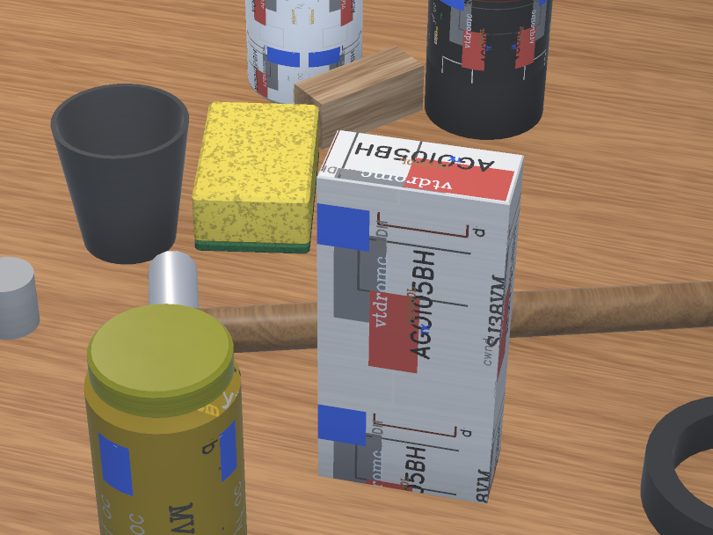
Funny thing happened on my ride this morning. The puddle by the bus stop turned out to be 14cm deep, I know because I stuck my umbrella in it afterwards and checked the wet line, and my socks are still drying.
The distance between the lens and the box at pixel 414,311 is 84cm.
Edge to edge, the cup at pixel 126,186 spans 7cm.
